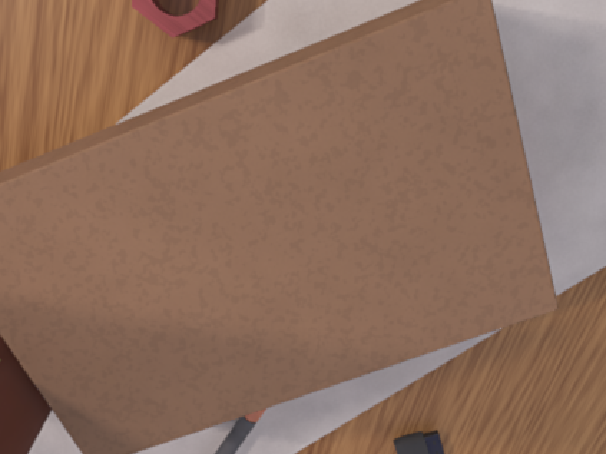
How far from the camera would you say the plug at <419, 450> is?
31.8 cm
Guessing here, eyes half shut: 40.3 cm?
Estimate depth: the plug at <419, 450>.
31.8 cm
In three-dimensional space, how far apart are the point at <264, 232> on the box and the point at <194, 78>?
8.4 cm
